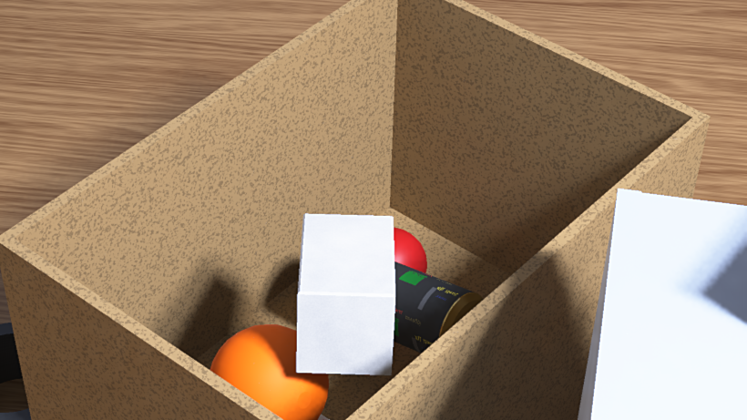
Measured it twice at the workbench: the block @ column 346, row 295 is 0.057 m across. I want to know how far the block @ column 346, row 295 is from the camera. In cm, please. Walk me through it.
Real size ≈ 5.7 cm (your figure)
Edge pixels: (297, 293), (395, 296)
Size in pixels = √((395 − 297)² + (296 − 293)²) = 98 px
Focal length ≈ 1580 px
Depth = focal length × real size ÷ size in pixels = 1580 × 5.7 ÷ 98 = 91.9 cm
